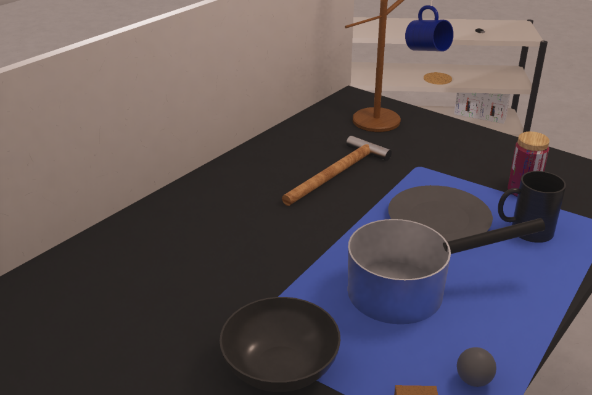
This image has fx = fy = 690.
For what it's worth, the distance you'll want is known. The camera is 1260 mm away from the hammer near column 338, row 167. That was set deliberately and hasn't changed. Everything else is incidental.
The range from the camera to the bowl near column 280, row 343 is 904 mm.
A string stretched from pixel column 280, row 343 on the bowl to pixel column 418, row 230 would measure 265 mm.
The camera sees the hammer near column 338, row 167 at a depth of 1260 mm.
